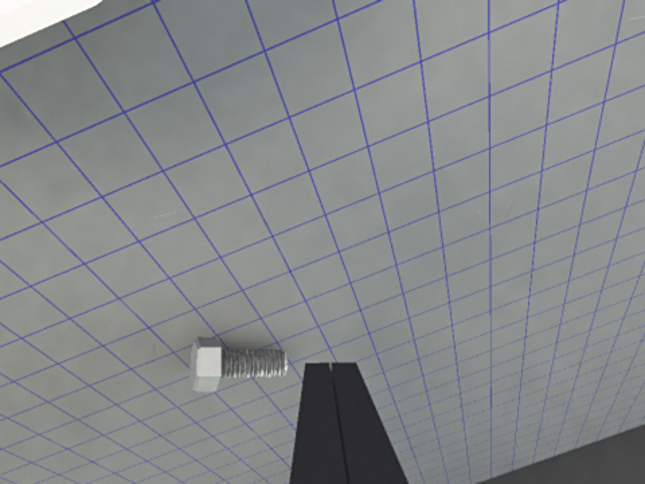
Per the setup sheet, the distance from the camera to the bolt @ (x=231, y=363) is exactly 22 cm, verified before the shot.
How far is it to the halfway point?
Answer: 11 cm.
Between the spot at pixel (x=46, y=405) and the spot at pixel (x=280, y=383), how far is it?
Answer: ~13 cm.
